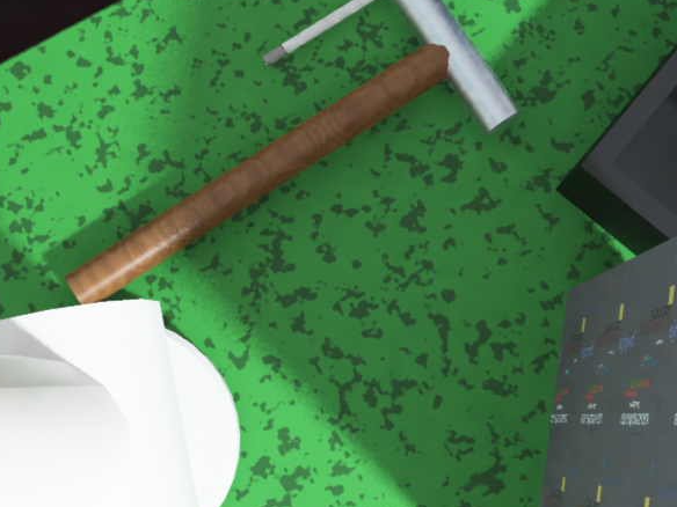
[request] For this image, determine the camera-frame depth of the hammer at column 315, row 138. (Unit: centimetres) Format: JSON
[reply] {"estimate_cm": 76.4}
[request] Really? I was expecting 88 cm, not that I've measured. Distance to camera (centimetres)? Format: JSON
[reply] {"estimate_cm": 76.4}
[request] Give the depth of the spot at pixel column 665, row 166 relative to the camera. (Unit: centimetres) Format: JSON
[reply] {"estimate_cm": 78.9}
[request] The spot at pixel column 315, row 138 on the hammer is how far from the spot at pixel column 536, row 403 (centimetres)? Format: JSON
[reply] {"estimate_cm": 20.7}
